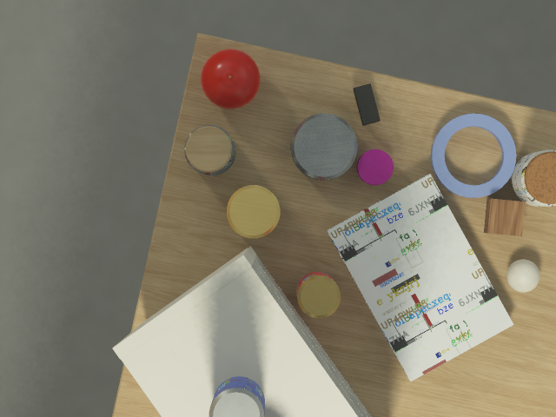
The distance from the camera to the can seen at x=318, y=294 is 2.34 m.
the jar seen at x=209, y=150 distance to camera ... 2.35 m
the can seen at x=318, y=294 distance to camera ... 2.34 m
